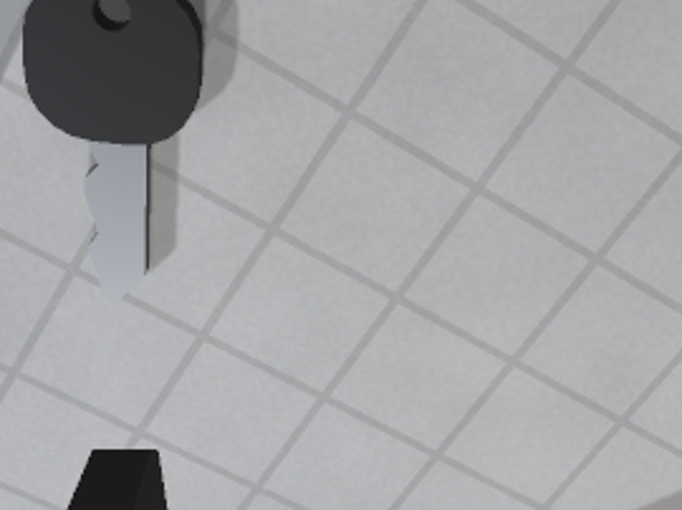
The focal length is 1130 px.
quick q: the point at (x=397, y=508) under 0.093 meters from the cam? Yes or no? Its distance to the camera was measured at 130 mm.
No.
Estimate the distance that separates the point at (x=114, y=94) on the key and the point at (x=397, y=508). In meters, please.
0.058 meters.
